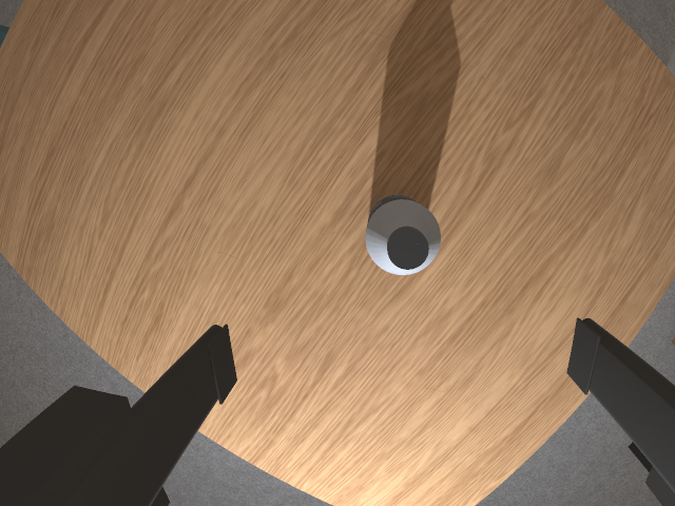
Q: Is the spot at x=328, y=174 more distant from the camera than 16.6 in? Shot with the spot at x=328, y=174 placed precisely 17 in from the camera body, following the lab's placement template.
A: yes
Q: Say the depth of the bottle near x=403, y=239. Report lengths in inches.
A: ~10.8 in
